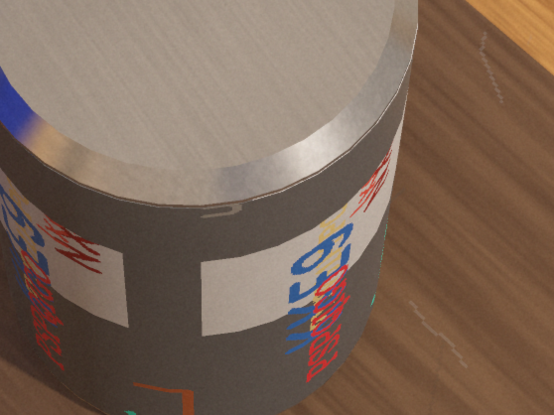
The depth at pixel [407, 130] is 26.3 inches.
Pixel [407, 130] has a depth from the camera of 26.3 inches.
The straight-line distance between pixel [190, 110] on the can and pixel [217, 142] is 0.4 inches.
